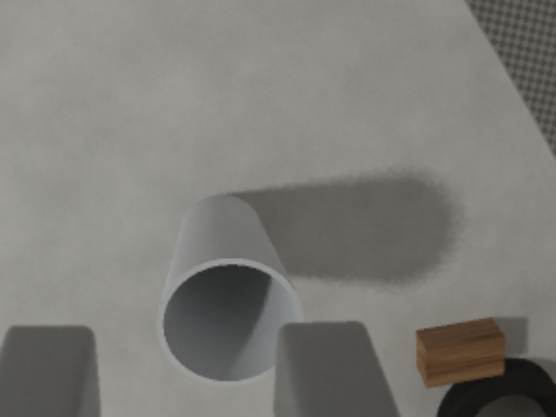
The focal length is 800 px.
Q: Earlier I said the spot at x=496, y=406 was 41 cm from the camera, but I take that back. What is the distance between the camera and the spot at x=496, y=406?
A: Measured from the camera, the spot at x=496, y=406 is 50.3 cm away.
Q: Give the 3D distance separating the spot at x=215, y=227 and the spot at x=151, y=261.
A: The 3D distance between the spot at x=215, y=227 and the spot at x=151, y=261 comes to 8.6 cm.
